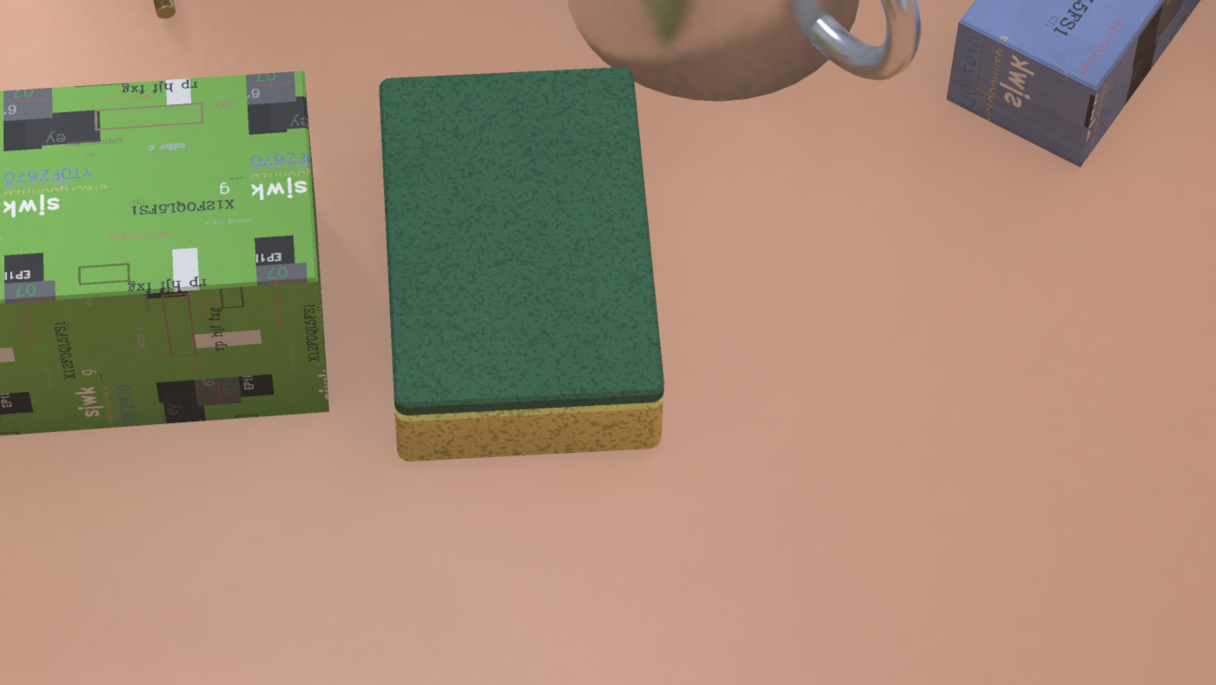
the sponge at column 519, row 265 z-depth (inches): 39.3
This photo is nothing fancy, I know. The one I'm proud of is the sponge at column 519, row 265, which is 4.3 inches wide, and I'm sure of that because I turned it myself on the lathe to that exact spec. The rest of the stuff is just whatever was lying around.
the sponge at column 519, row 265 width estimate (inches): 4.3
